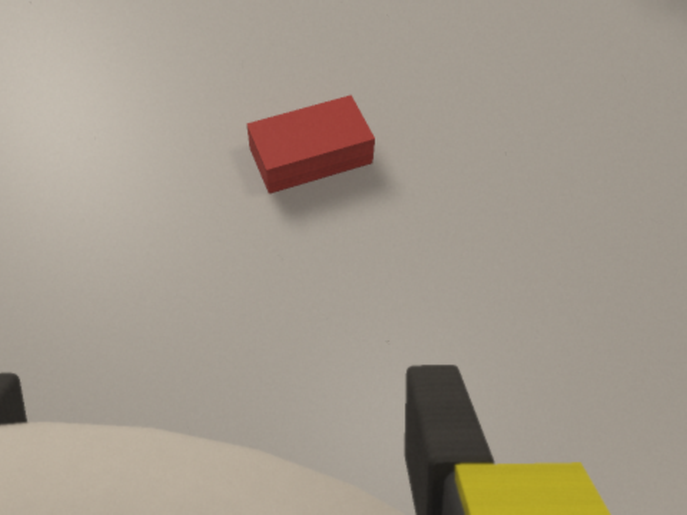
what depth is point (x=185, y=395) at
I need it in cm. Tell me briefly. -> It's roughly 24.9 centimetres from the lens.
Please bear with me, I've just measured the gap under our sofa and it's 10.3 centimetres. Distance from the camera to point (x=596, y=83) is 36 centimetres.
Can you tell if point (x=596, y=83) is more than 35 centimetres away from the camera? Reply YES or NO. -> YES.
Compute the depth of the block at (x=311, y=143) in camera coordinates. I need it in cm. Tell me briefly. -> 31.2 centimetres.
